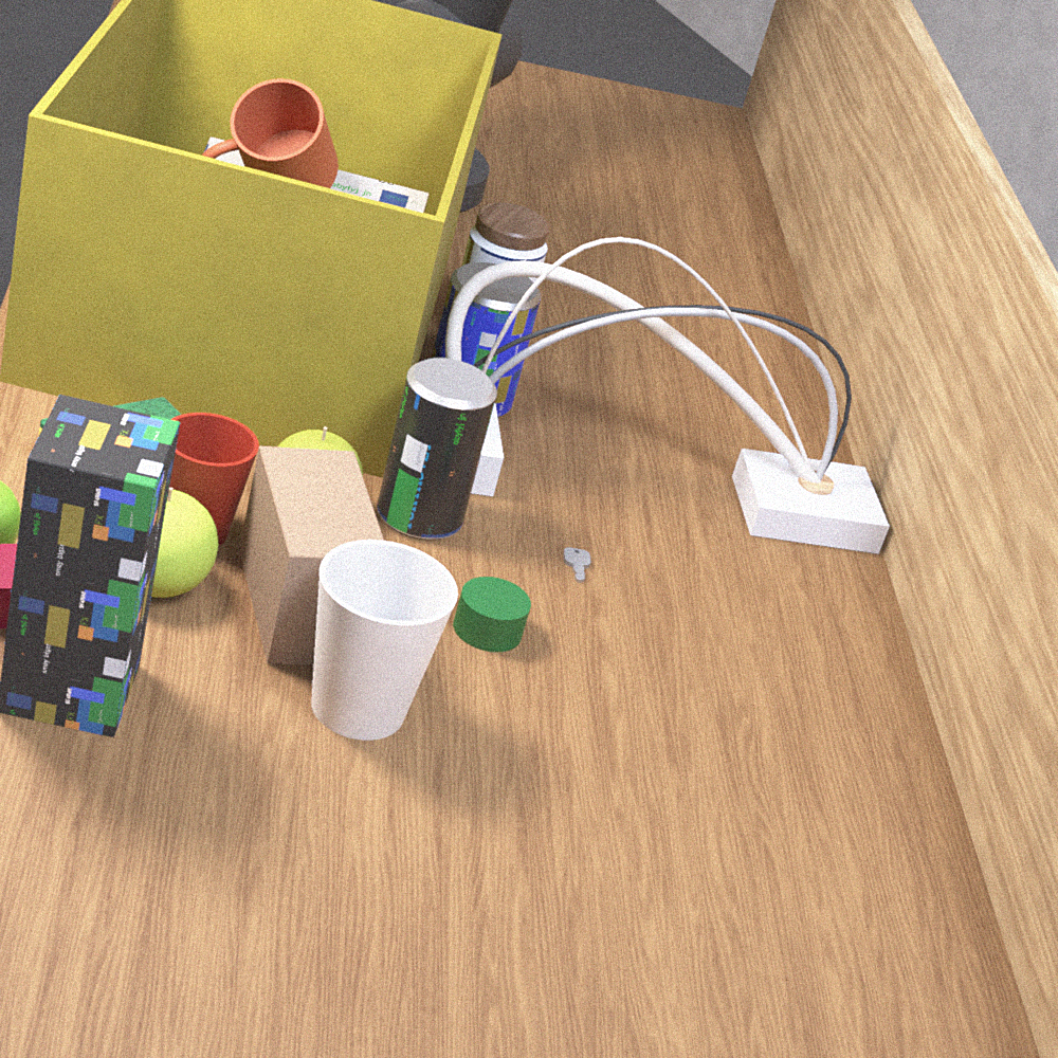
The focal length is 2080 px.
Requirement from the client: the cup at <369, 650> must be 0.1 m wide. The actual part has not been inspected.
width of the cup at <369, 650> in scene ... 0.08 m
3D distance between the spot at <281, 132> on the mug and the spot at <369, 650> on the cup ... 0.68 m
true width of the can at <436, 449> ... 0.06 m
